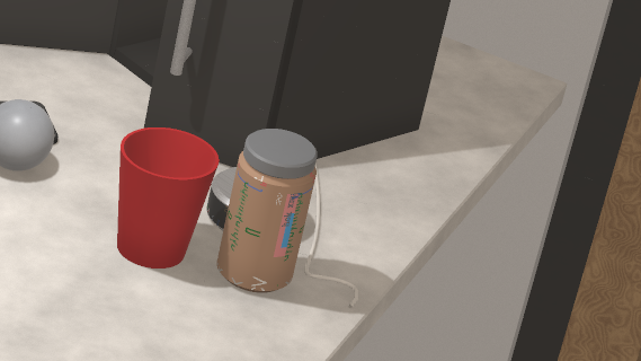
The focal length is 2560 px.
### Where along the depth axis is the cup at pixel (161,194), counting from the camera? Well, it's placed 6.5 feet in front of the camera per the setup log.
The cup at pixel (161,194) has a depth from the camera of 6.5 feet.

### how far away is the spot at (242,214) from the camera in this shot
The depth of the spot at (242,214) is 6.5 feet.

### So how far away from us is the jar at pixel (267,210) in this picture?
The camera is separated from the jar at pixel (267,210) by 6.5 feet.

